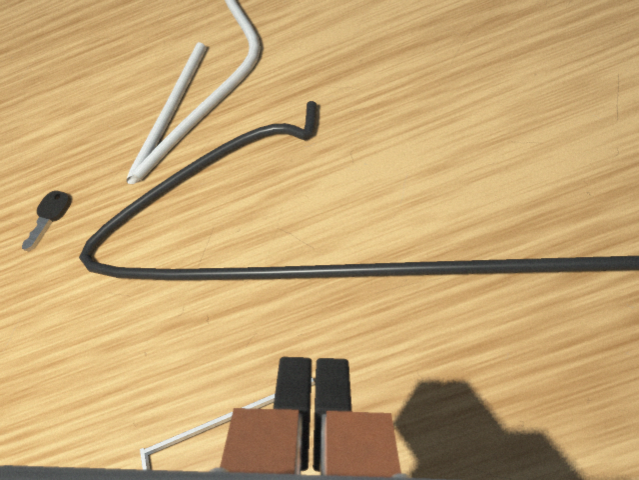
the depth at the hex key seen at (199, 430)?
The hex key seen at (199, 430) sits 0.241 m from the camera.
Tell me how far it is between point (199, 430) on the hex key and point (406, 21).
Going straight from point (199, 430) on the hex key to point (406, 21) covers 0.242 m.
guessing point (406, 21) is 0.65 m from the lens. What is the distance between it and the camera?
The depth of point (406, 21) is 0.333 m.
